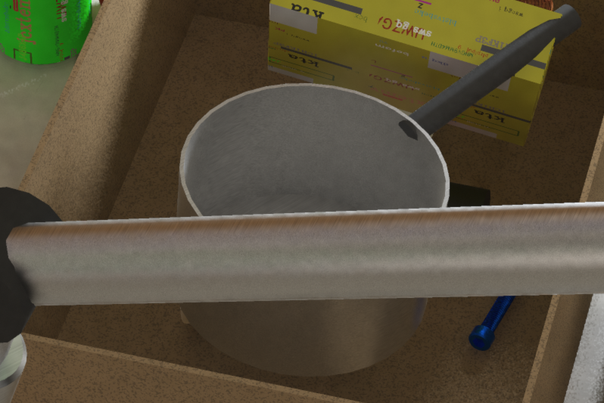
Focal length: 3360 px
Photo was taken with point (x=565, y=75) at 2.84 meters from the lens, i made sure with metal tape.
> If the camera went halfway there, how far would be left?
That comes to 1.42 meters.
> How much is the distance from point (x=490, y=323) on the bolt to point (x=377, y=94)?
0.22 meters
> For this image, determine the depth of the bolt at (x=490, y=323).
2.63 meters from the camera.
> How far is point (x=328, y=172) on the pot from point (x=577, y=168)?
Straight line: 0.27 meters.
